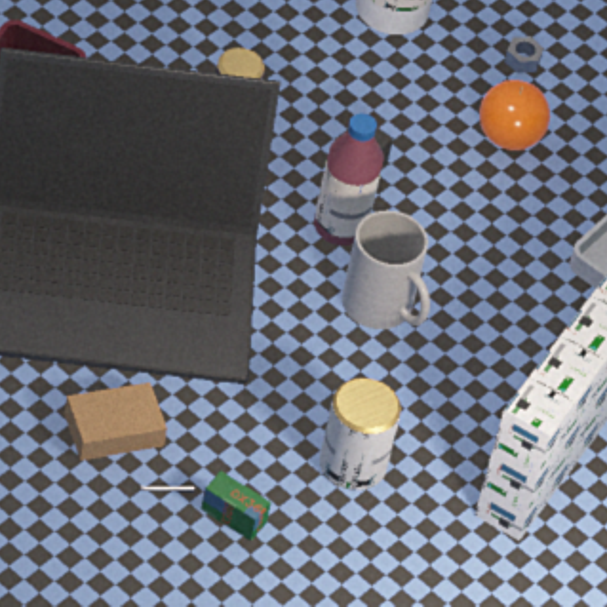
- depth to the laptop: 5.08 meters
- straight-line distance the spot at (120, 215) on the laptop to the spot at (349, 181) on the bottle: 0.26 meters
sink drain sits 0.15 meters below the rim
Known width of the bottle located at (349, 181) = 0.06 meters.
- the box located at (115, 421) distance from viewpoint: 4.92 meters
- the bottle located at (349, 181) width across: 0.06 meters
